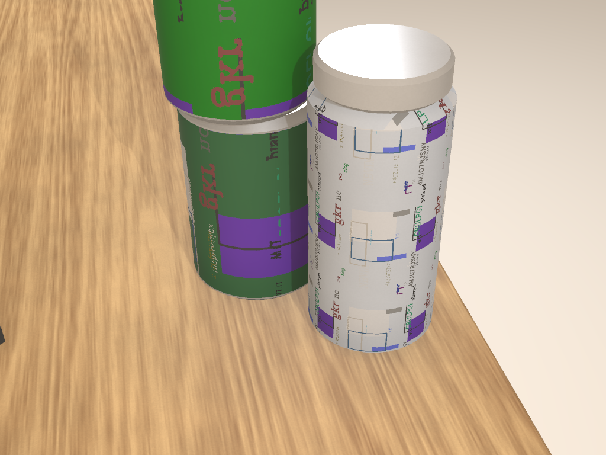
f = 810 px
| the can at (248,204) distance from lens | 15.7 in. |
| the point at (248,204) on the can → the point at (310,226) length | 1.4 in. |
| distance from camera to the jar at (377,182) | 13.4 in. |
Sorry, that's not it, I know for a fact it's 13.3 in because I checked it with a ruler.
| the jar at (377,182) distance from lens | 13.3 in. |
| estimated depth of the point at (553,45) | 100.2 in. |
